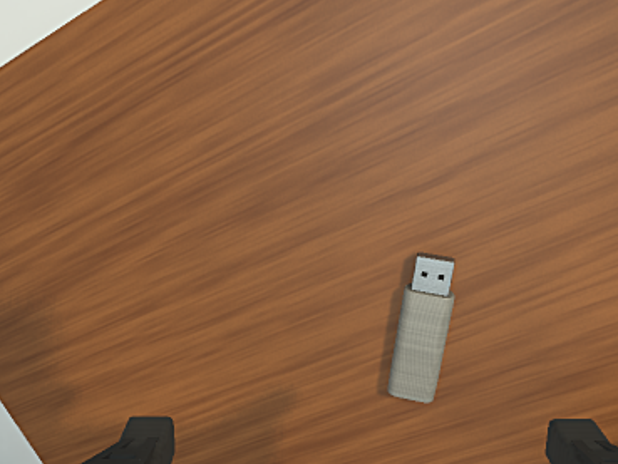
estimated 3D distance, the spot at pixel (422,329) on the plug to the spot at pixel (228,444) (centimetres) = 9.7
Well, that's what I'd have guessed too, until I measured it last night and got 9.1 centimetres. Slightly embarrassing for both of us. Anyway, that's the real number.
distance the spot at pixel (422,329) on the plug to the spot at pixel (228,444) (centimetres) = 9.1
